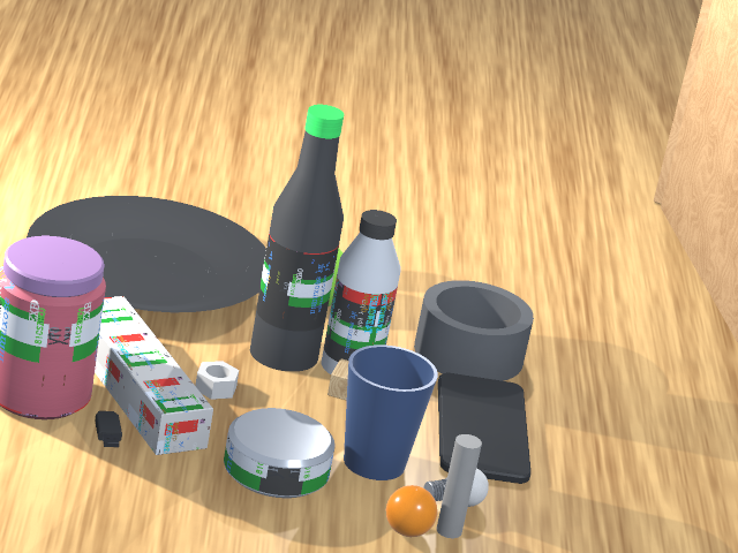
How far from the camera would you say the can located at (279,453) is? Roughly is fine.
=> 183 cm
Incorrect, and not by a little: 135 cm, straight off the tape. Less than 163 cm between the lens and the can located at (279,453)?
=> Yes
